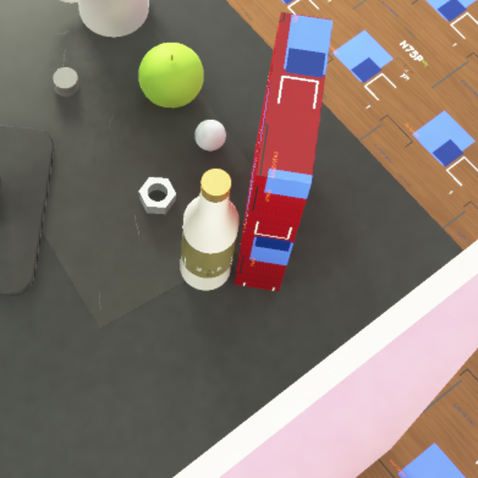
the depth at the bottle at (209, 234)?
122.9 cm.
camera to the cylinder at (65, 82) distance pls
145.5 cm.
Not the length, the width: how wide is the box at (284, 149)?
5.6 cm.
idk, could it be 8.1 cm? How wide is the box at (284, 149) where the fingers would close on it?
5.6 cm.
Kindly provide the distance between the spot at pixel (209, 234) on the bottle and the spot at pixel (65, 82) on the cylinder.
33.9 cm.
